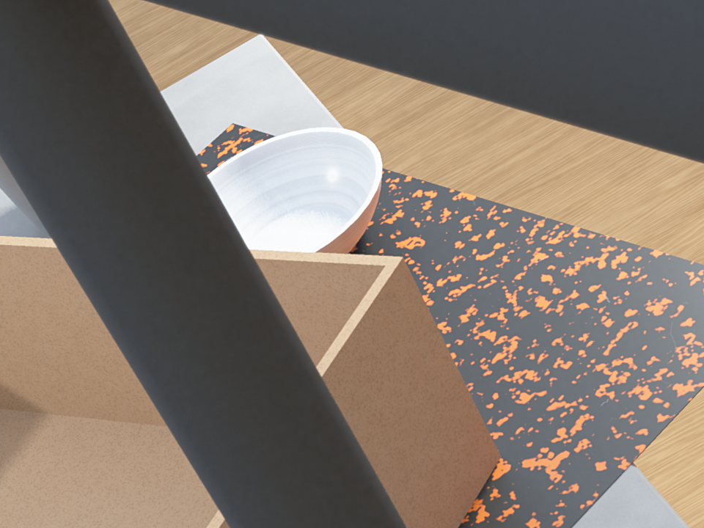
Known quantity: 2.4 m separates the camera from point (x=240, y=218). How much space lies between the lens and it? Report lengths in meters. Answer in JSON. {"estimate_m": 2.4}
